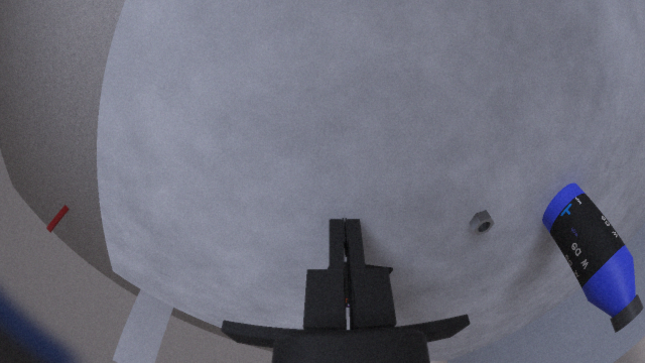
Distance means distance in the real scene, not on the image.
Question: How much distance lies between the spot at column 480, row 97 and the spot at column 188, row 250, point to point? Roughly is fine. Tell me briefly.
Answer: It comes to 0.24 metres.

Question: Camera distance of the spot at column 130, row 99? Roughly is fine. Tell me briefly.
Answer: It's 0.1 metres away.

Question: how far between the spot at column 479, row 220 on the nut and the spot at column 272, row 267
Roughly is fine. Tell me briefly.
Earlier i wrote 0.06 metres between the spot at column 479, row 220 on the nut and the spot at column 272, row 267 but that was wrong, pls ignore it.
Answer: That's roughly 0.16 metres.

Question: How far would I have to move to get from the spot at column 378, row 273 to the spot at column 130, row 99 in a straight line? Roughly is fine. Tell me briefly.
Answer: 0.17 metres or so.

